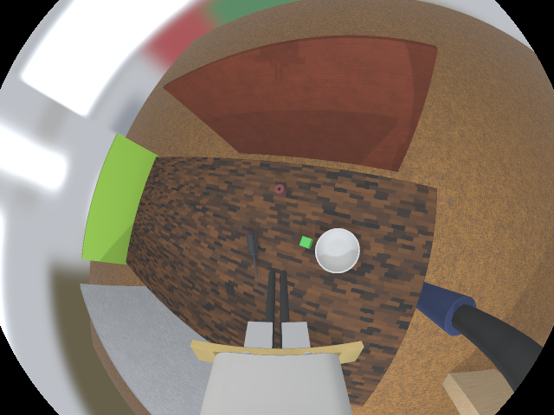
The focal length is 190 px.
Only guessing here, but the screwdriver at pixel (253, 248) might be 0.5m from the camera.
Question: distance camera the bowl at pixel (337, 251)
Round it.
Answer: 0.36m

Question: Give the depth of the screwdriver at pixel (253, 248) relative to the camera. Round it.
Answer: 0.42m

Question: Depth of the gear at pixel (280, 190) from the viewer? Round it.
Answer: 0.42m

